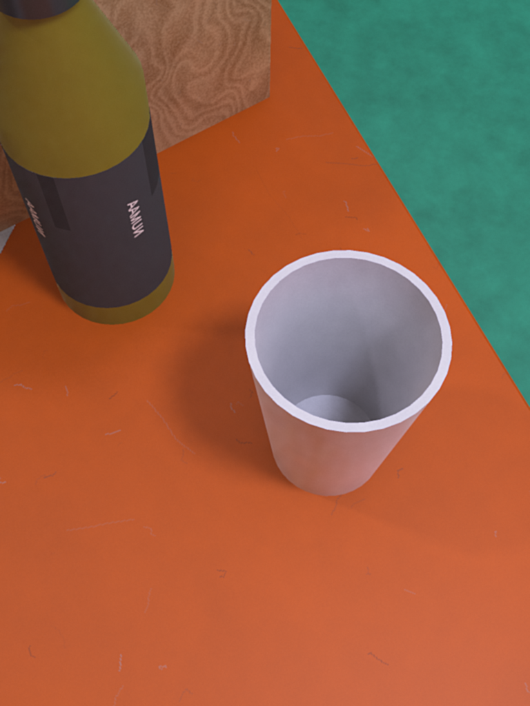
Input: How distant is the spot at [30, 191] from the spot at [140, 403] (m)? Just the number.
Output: 0.104
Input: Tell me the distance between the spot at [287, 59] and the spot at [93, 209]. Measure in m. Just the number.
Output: 0.199
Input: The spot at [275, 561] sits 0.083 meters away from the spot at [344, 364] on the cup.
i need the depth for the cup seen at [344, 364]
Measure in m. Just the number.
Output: 0.341
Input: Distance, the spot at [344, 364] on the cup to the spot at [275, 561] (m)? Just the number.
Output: 0.083
